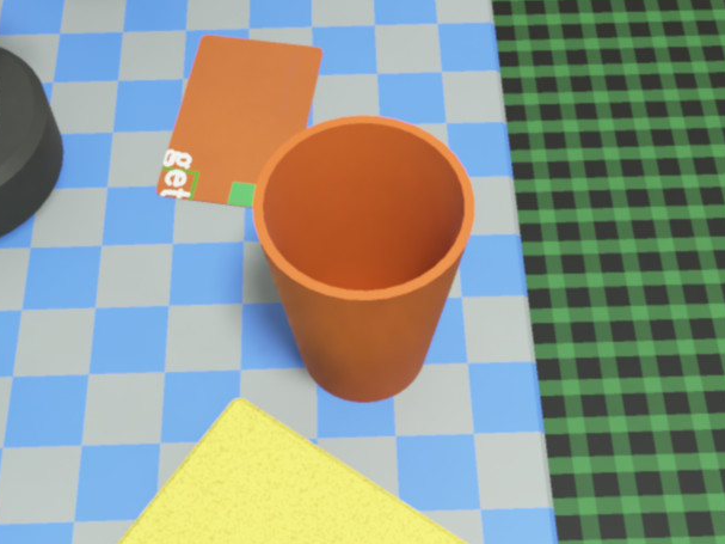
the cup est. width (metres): 0.063
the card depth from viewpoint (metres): 0.468
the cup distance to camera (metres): 0.395
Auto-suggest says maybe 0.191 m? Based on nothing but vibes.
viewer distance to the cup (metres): 0.395
